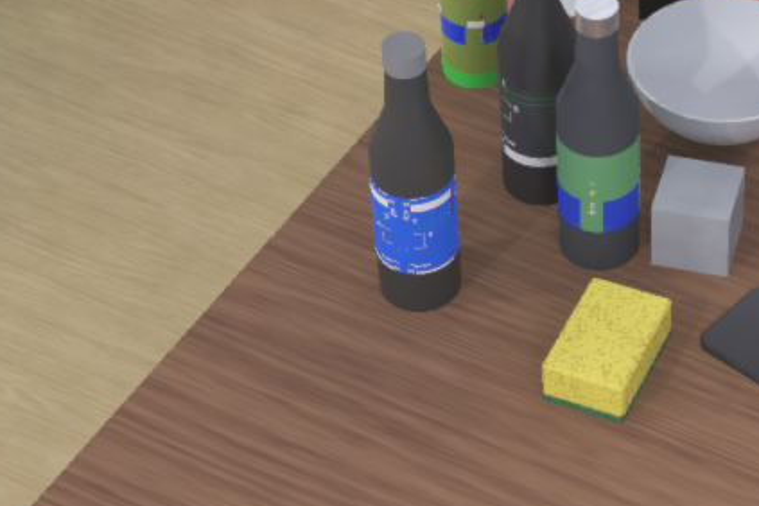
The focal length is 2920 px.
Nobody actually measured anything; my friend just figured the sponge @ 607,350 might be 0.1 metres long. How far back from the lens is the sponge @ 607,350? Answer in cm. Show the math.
Physical size: about 9.9 cm
Opposite edges: (575, 407), (638, 290)
Size in the image = sqrt((638 - 575)^2 + (407 - 290)^2) = 133 px
Depth = focal length * physical size / size in the image = 2920 * 9.9 / 133 = 217.4 cm
